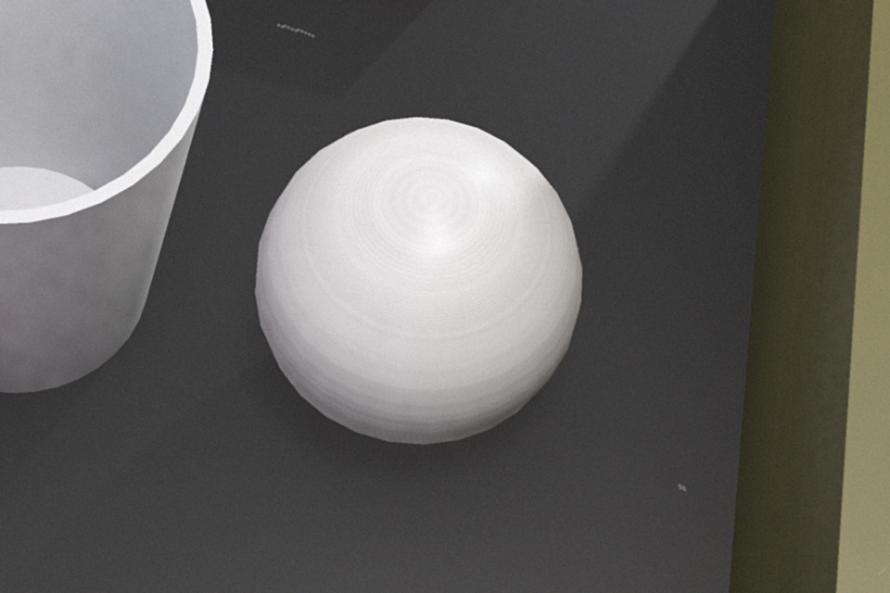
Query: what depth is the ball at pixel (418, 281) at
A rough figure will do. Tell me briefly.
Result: Looks like 30 in.
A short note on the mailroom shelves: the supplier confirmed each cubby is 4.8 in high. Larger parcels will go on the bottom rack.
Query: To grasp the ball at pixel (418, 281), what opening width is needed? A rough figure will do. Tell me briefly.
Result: Just about 3 in.
